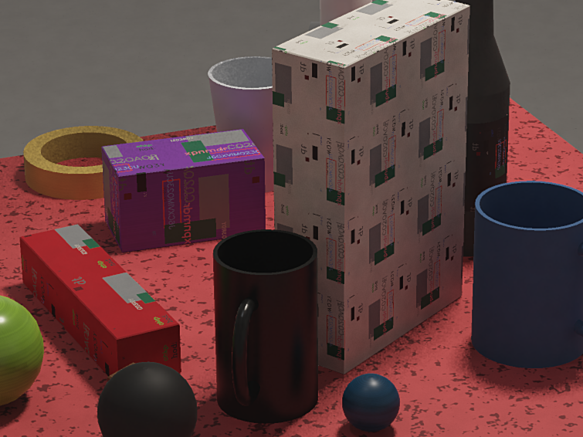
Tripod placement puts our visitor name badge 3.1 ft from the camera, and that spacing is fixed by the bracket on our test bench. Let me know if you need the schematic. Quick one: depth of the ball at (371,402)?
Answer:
Around 4.8 ft
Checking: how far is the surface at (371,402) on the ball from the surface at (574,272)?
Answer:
Around 0.6 ft
